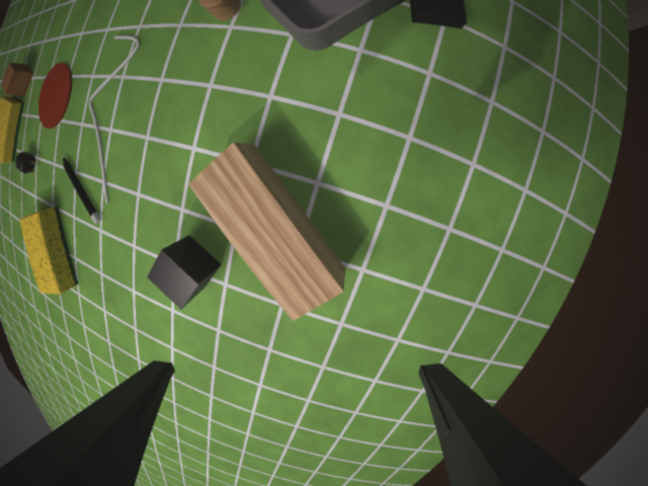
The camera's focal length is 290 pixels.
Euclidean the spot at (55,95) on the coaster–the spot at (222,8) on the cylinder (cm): 27
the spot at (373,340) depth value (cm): 26.5
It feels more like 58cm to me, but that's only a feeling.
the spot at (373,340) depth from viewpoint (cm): 26.5
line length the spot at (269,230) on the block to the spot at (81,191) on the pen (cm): 25.6
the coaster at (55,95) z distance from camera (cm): 21.9
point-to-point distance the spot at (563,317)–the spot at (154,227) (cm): 181.2
